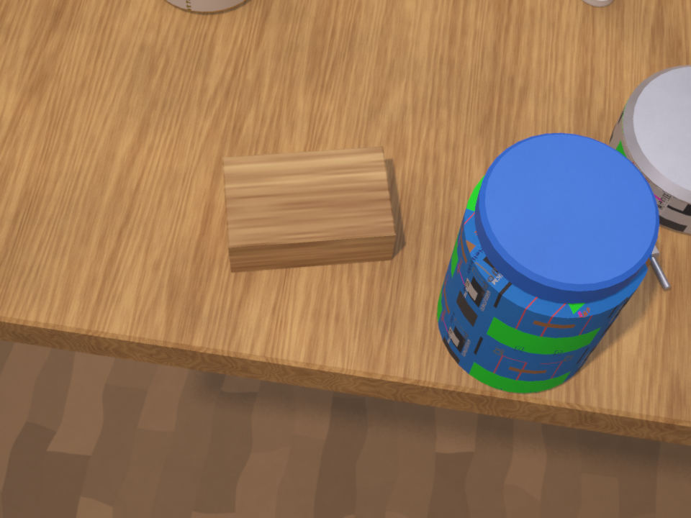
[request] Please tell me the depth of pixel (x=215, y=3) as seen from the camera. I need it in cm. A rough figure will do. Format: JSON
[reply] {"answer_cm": 56}
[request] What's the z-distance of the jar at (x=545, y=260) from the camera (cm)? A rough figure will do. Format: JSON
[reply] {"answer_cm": 39}
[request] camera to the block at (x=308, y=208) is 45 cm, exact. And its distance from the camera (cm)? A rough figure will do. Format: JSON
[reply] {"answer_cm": 45}
